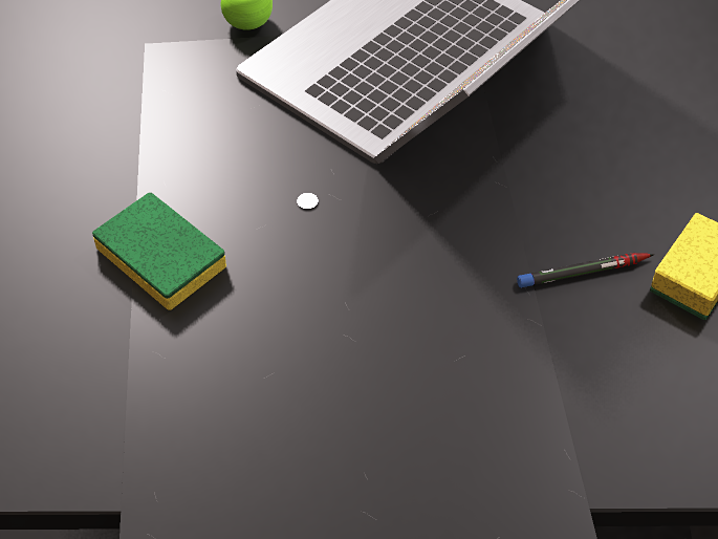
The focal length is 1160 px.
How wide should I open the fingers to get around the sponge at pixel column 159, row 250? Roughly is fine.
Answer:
8 cm
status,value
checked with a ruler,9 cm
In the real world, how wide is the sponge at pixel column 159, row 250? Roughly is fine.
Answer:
9 cm
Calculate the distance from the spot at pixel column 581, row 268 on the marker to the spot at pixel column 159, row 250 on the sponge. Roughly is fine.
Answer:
48 cm
